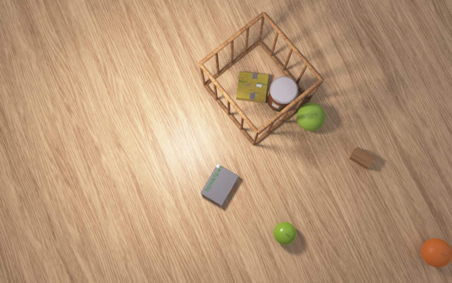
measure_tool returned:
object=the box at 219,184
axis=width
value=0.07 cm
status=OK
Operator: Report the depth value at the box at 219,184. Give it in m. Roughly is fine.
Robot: 1.23 meters
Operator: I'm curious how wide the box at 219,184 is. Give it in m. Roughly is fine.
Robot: About 0.07 meters, going by the photo. Is 0.07 cm a typo?
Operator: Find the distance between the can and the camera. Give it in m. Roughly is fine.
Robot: 1.18 meters
